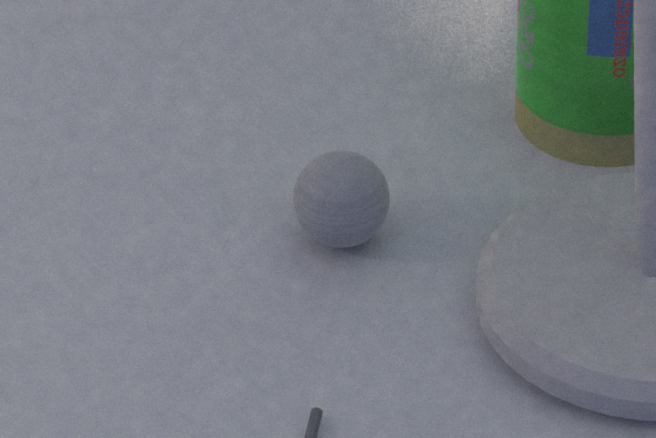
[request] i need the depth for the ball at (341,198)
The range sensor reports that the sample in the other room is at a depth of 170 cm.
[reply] 80.7 cm.
